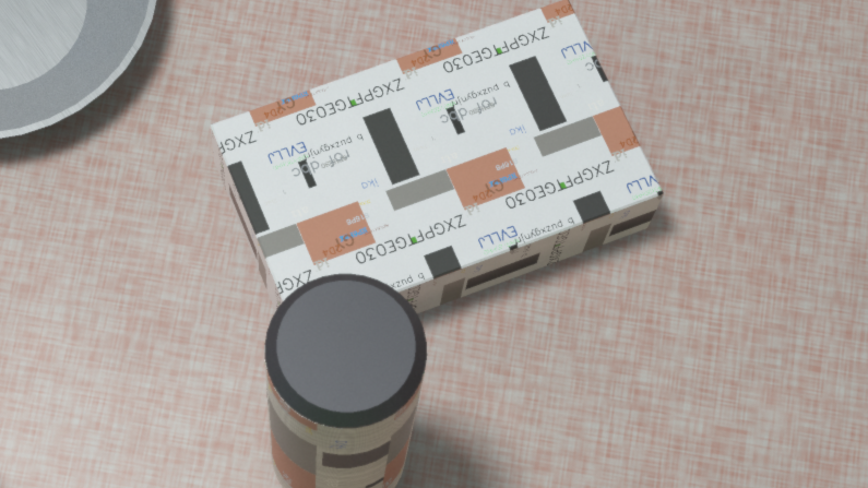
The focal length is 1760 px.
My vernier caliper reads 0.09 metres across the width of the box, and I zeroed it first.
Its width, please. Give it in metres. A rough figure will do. 0.09 metres
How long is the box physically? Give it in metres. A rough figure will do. approximately 0.14 metres
